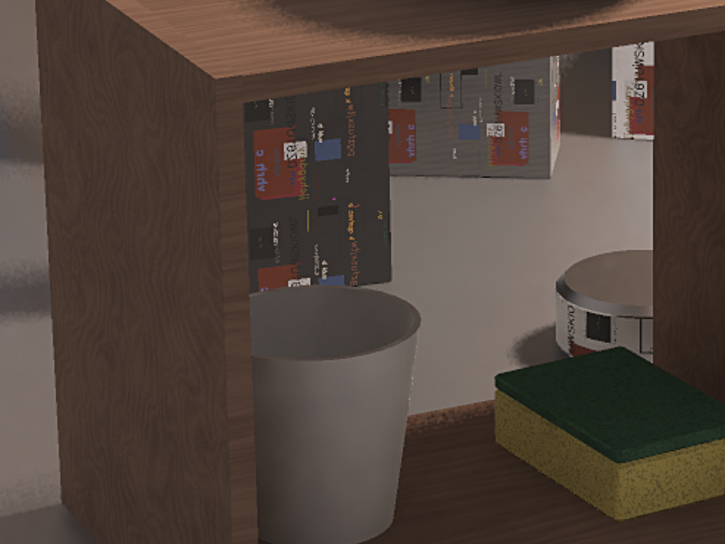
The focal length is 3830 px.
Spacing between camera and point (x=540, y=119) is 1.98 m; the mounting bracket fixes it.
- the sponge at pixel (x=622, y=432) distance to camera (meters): 1.56
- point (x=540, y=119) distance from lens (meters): 1.98
